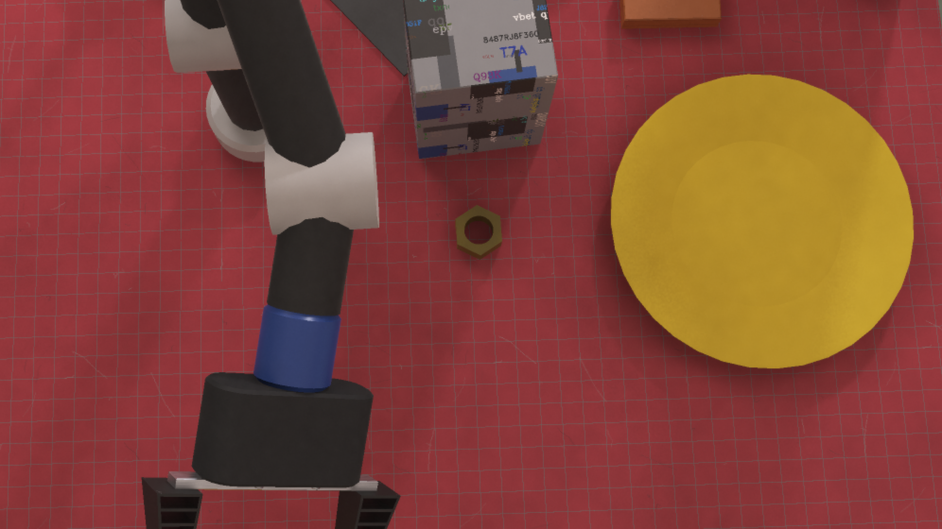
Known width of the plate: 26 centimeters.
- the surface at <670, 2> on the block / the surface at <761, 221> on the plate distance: 21.3 centimeters.
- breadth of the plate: 26 centimeters.
